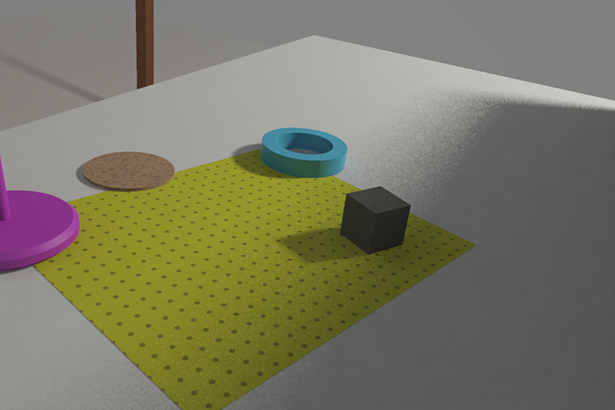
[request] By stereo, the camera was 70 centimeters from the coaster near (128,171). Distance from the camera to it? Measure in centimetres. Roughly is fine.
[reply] 70 centimeters, going by the figure you gave.
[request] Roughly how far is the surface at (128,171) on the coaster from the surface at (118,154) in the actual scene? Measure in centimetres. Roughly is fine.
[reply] I get 5 centimeters.
